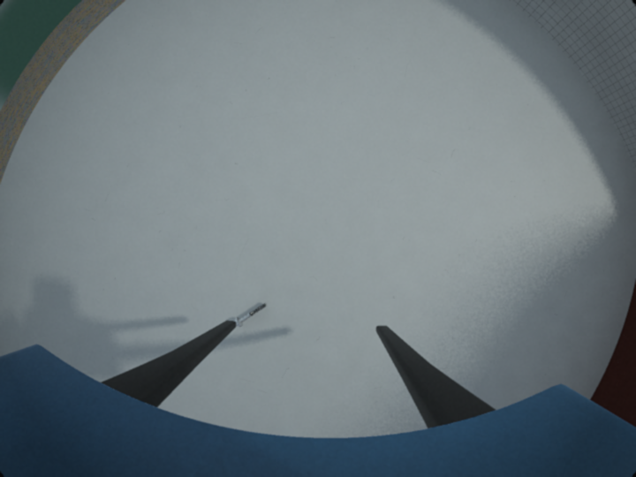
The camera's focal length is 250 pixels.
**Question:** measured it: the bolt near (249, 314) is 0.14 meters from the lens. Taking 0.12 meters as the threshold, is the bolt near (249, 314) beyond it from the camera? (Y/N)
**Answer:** Y

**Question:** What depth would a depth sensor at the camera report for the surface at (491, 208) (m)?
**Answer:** 0.152

